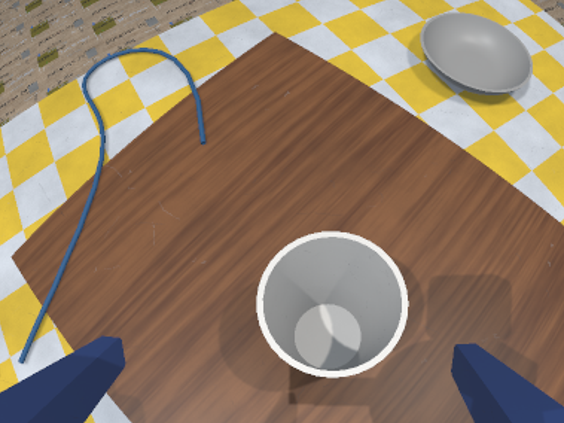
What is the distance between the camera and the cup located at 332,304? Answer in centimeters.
Approx. 28.3 centimetres

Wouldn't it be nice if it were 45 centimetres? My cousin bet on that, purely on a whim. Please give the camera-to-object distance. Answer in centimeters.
Approx. 28.3 centimetres

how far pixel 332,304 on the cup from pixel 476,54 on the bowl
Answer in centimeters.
Approx. 29.2 centimetres

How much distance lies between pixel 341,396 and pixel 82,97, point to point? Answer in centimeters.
Approx. 36.3 centimetres

